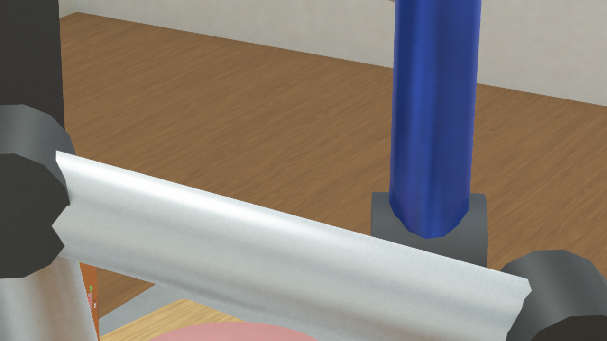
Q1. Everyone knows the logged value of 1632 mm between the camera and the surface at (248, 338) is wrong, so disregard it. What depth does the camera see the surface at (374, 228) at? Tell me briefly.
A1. Looks like 1688 mm.

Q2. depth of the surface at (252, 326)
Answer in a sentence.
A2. It's 1805 mm away.

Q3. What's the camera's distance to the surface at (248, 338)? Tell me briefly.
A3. About 1786 mm from the camera.

